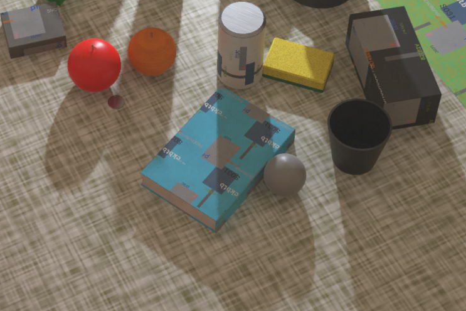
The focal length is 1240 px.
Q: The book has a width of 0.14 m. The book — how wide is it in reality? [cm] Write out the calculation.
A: True span = 14.0 cm (given)
Answer: 14.0 cm
